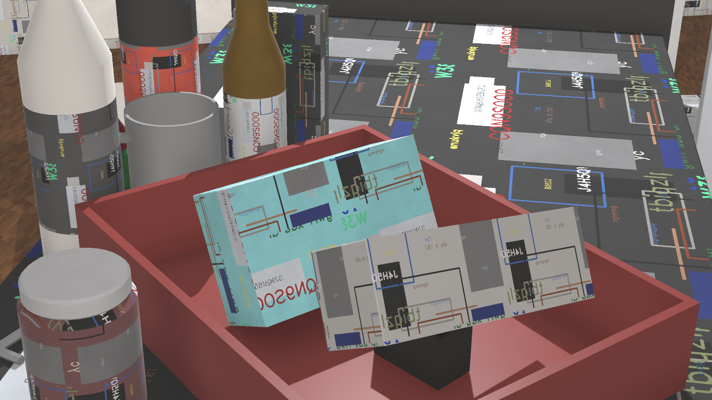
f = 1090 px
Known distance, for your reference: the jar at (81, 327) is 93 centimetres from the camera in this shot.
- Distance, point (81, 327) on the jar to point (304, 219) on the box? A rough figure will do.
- 27 centimetres
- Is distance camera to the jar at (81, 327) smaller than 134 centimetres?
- Yes
